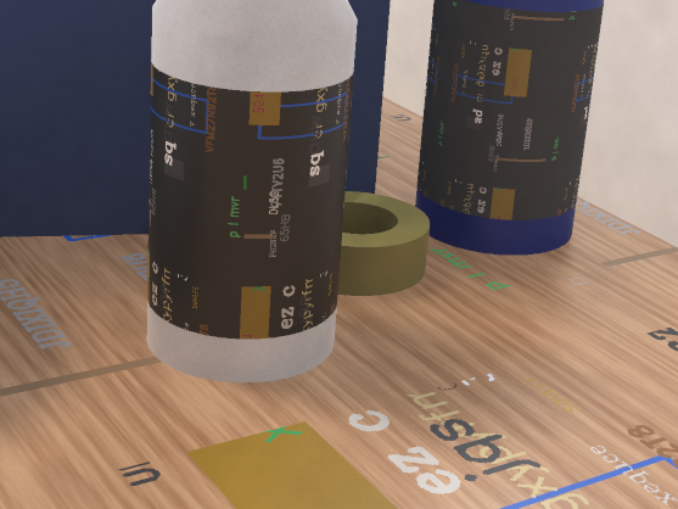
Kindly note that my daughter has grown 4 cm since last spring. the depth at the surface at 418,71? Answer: 109 cm
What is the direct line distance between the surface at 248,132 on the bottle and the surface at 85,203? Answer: 14 cm
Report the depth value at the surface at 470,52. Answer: 49 cm
